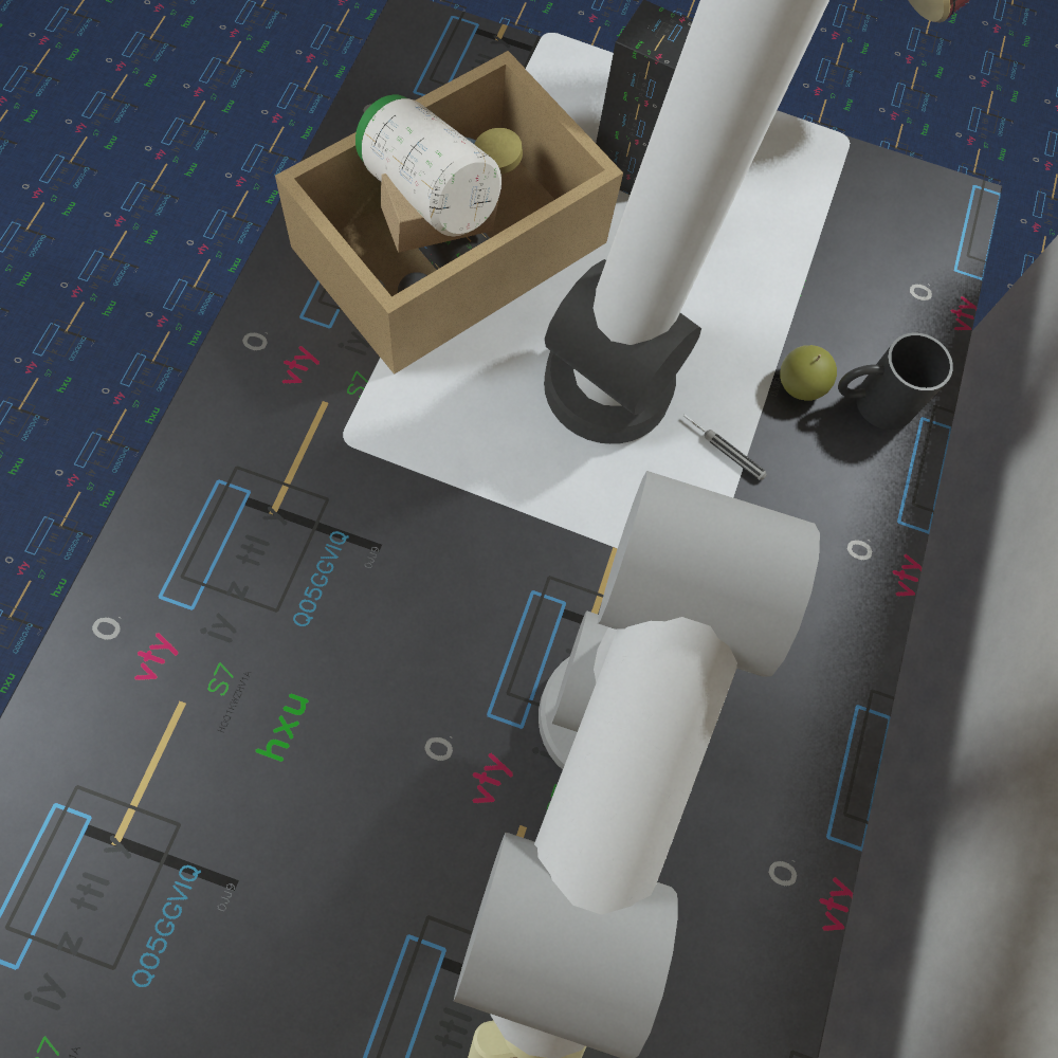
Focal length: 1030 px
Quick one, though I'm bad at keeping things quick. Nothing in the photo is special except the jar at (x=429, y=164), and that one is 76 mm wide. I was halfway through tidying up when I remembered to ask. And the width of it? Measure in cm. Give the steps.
Actual size = 7.6 cm (given)
There's nothing to calculate: the width is 7.6 cm.
